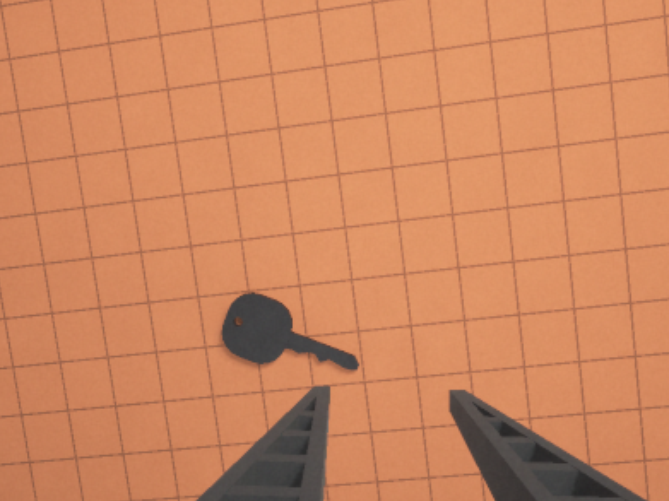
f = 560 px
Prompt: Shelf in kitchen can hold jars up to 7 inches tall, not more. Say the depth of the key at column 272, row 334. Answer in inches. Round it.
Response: 9

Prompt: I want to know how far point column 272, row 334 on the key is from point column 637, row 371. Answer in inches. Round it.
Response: 6

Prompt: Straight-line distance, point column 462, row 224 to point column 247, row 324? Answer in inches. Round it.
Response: 4

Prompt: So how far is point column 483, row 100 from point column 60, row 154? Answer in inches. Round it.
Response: 7

